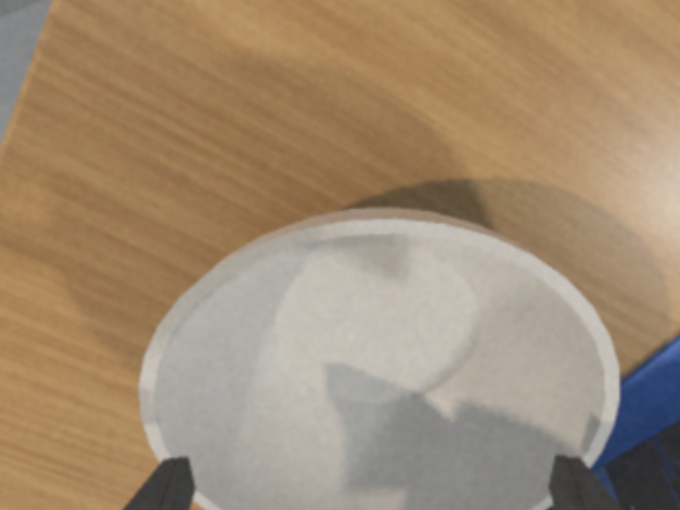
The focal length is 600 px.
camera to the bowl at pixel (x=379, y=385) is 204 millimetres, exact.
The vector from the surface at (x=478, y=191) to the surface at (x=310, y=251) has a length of 51 millimetres.
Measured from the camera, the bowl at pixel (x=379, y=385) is 204 millimetres away.
